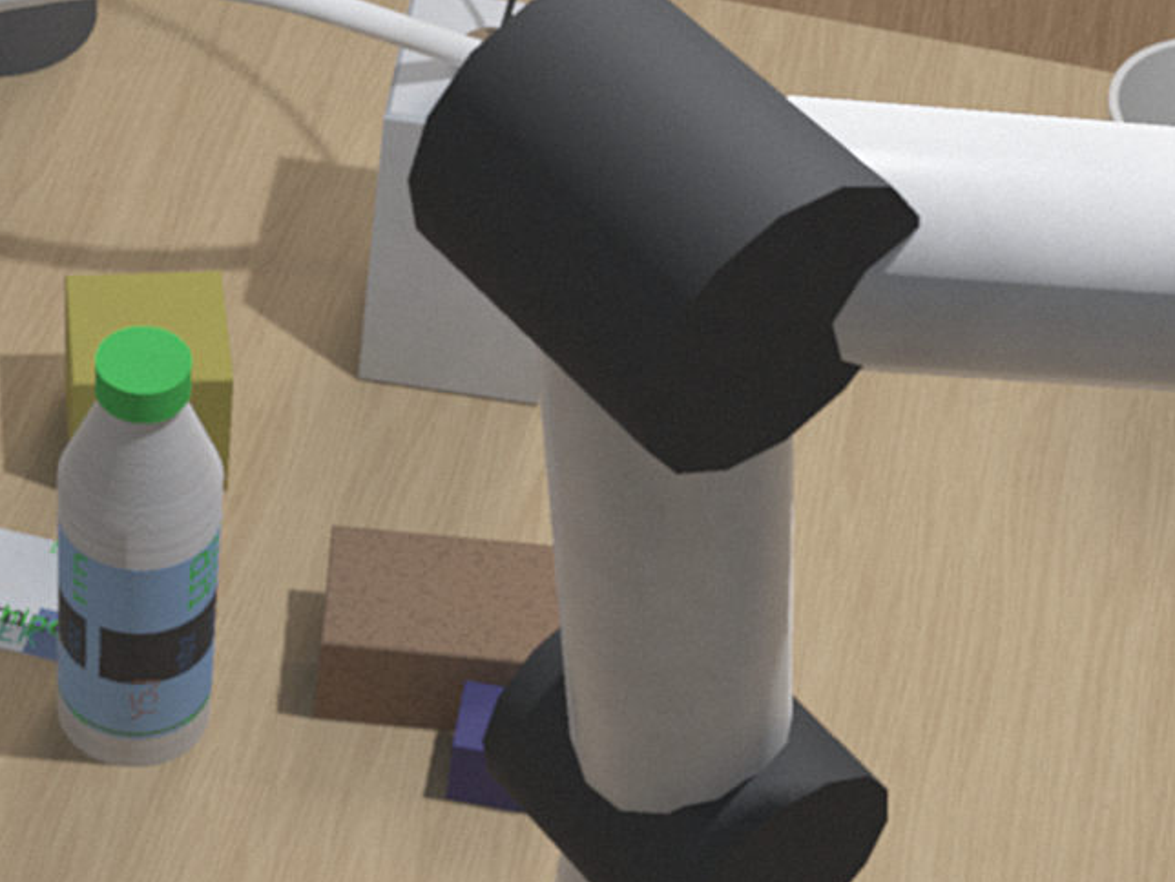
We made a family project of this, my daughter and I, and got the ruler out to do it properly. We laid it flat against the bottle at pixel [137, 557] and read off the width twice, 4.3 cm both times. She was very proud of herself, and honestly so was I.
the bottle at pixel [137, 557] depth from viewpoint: 86.3 cm
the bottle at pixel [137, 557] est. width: 4.3 cm
